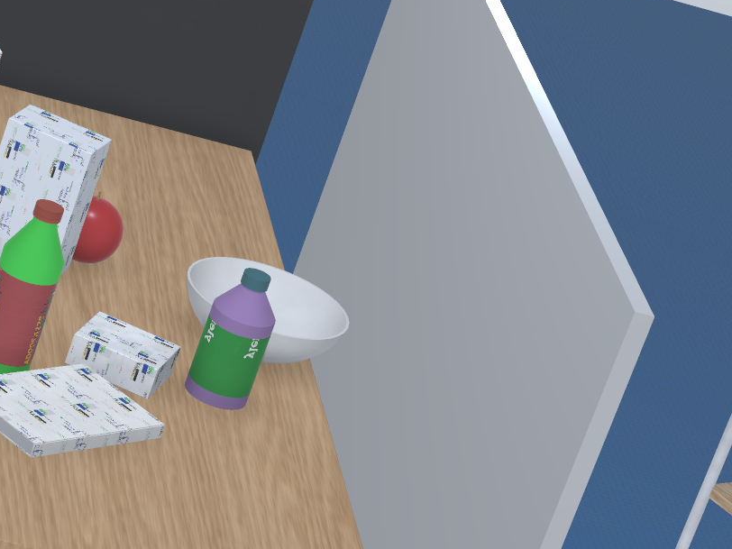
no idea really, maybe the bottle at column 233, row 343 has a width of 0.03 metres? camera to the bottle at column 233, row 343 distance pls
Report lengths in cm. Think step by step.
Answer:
Physical span ~ 6.8 cm
Edges: (205, 327), (265, 348)
Span in pixels = sqrt((265 - 205)**2 + (348 - 327)**2) = 64 px
Focal length ~ 3660 px
Depth = focal length * physical span / span in pixels = 3660 * 6.8 / 64 = 388.9 cm
